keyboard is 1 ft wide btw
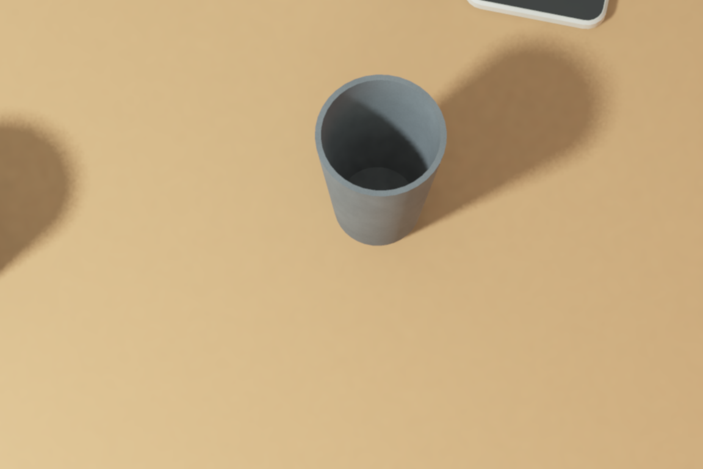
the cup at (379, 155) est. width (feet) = 0.2
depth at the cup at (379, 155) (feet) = 5.1
